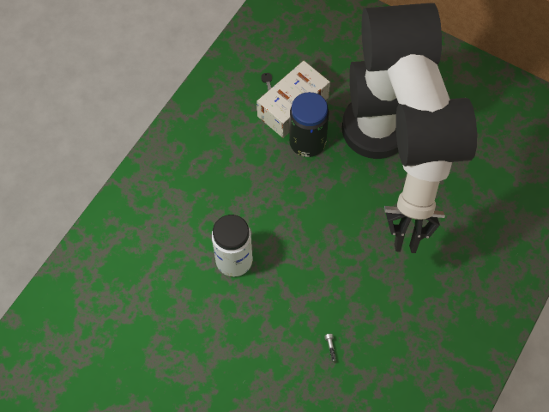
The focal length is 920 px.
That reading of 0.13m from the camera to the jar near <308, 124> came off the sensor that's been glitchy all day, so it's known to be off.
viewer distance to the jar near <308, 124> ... 1.66m
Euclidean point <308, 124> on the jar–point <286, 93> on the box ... 0.13m
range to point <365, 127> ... 1.73m
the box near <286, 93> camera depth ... 1.77m
